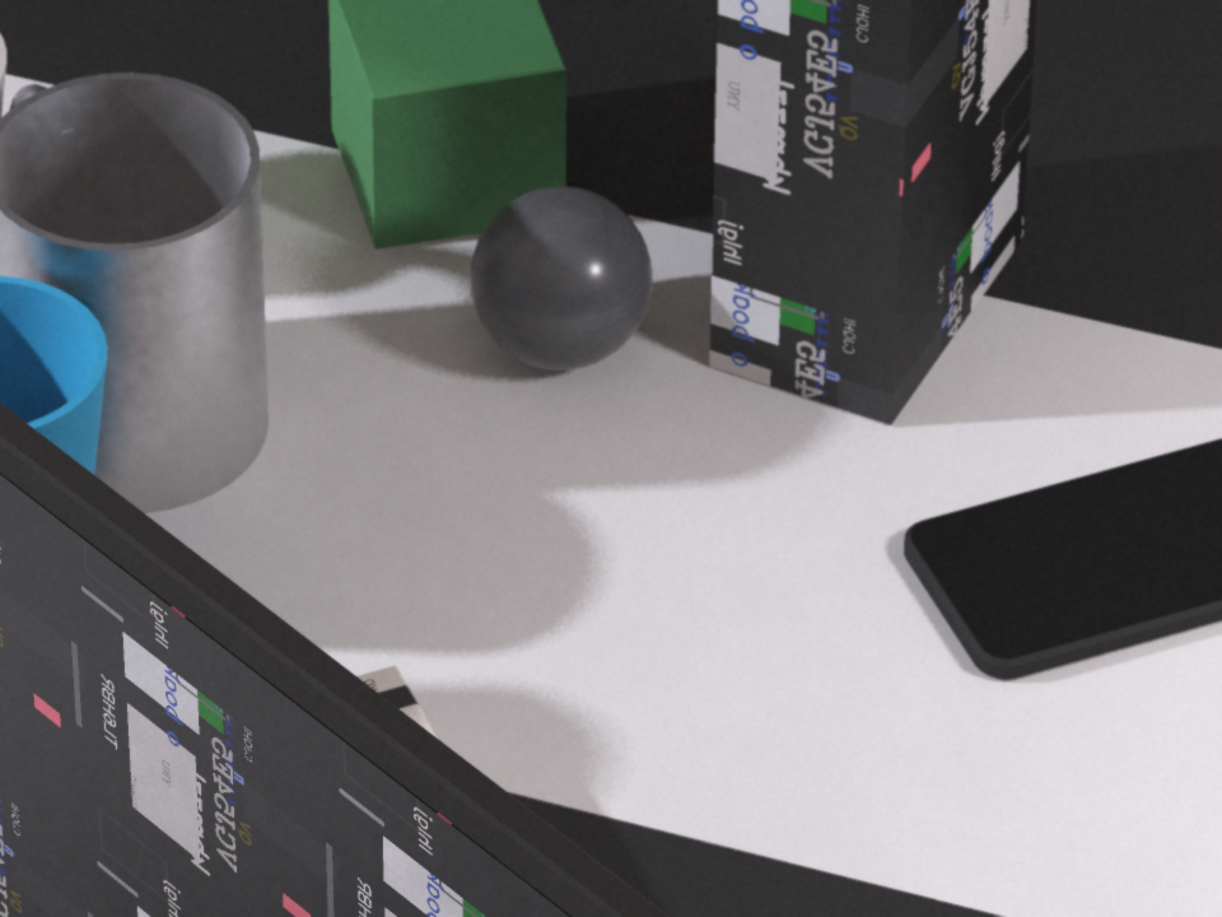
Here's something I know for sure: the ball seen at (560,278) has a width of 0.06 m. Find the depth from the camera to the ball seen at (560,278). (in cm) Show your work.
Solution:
Physical size = 6.0 cm, as given
Edges: (470, 278), (652, 278)
Apparent size = 652 − 470 = 182 px
Focal length ≈ 6810 px
Distance = focal length × physical size / apparent size = 6810 × 6.0 / 182 = 224.5 cm
